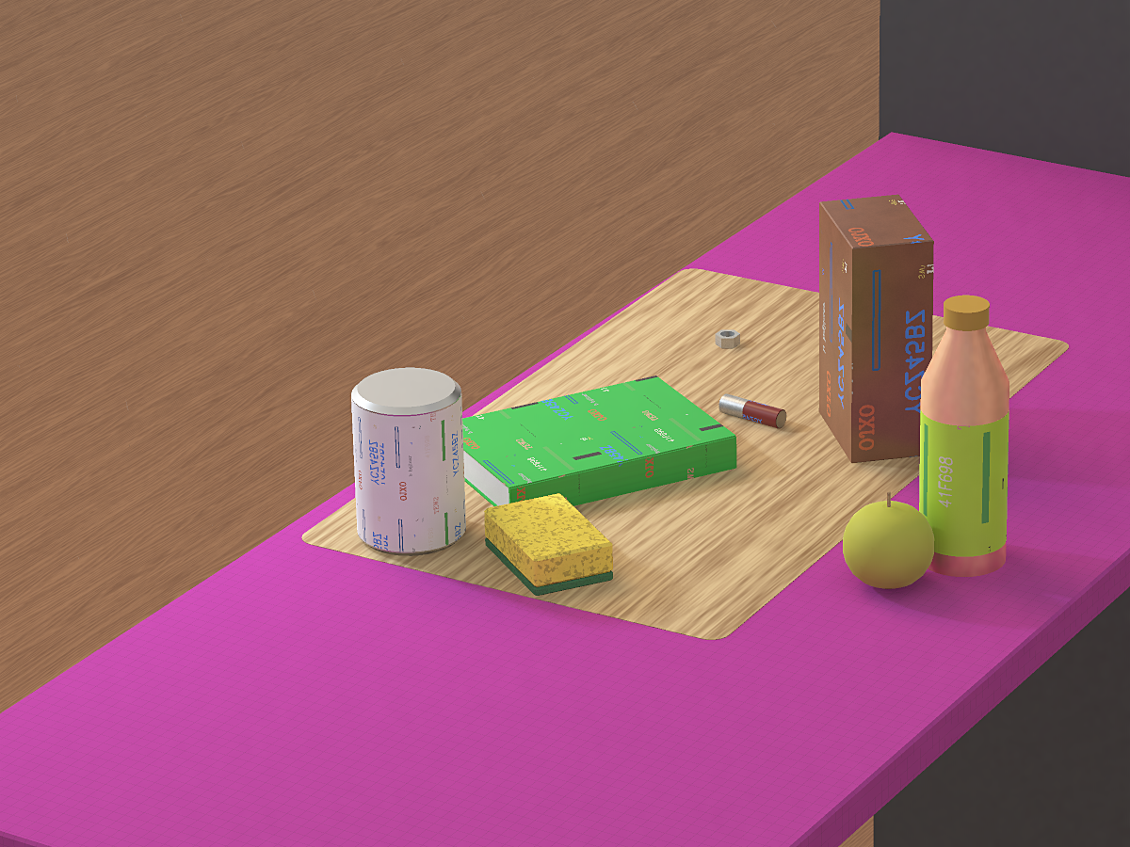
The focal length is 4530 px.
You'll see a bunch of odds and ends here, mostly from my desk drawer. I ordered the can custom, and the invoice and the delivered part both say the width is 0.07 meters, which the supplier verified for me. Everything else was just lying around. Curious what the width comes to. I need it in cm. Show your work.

Actual span = 7.0 cm, as given
No estimate is needed, so the answer is 7.0 cm.
